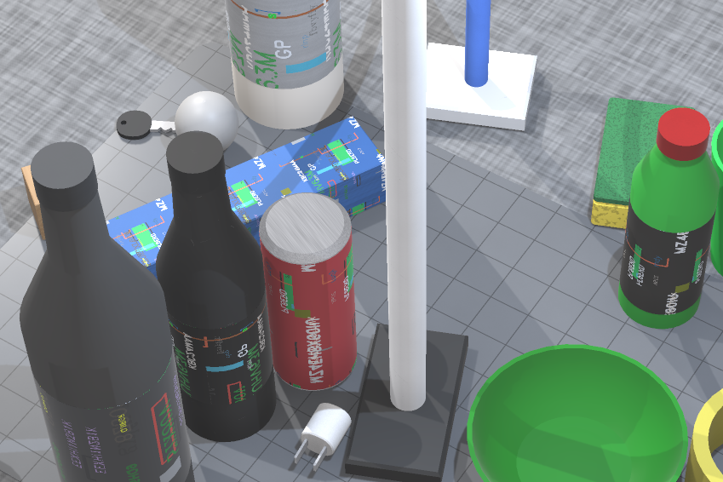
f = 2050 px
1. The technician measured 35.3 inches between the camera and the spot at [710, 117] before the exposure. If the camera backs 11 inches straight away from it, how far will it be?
46.3 inches
